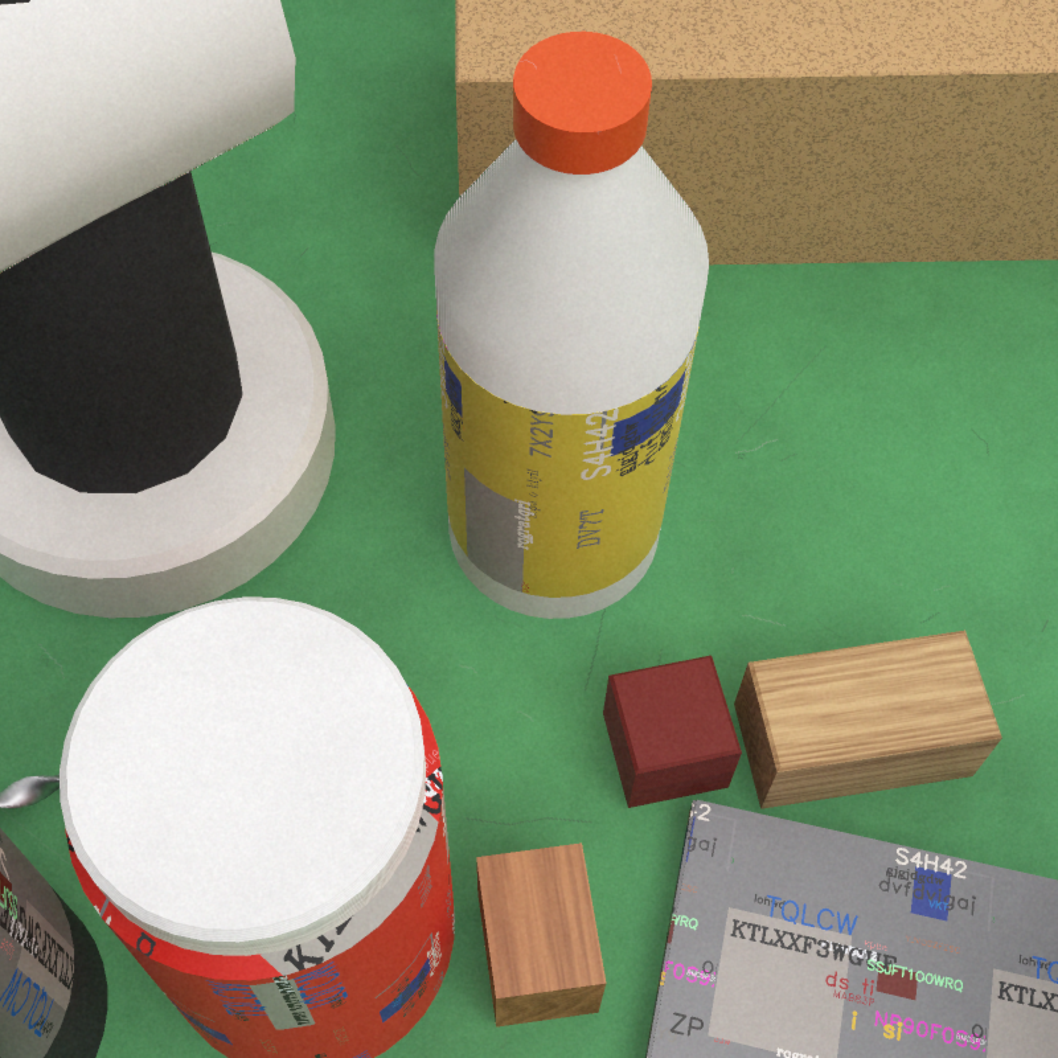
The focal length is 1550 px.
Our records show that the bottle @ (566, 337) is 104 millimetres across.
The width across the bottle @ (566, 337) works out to 104 millimetres.
